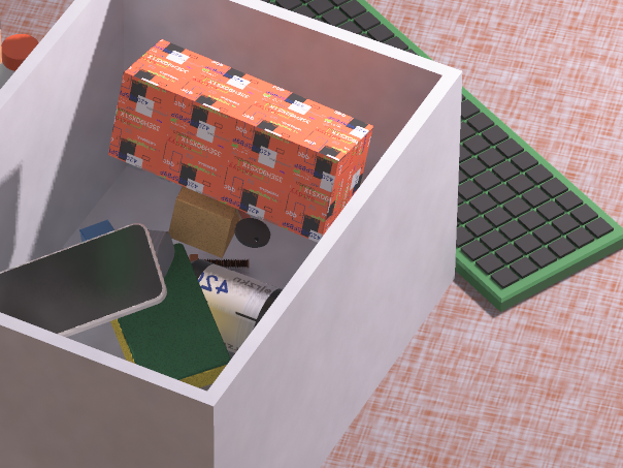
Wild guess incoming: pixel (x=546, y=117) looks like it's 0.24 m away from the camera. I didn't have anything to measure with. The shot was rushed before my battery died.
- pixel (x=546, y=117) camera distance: 4.28 m
